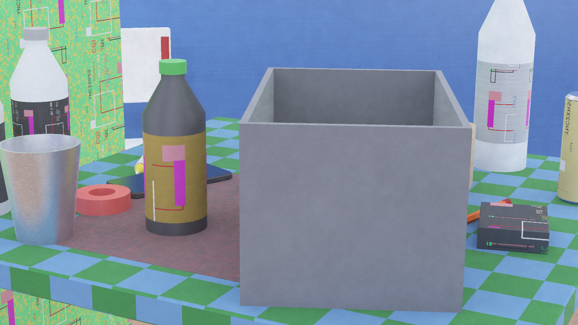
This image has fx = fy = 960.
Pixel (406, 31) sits 389.5 centimeters from the camera.
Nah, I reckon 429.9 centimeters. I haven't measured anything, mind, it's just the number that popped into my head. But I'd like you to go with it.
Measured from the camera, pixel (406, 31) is 389.5 centimeters away.
